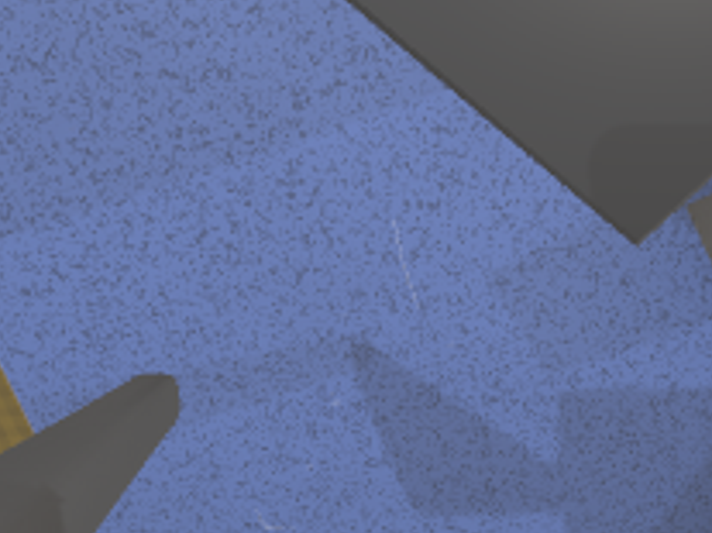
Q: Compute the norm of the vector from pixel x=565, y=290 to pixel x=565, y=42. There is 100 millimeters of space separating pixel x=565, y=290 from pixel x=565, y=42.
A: Straight line: 100 millimeters.
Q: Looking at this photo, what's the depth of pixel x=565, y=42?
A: The camera is 54 millimeters from pixel x=565, y=42.
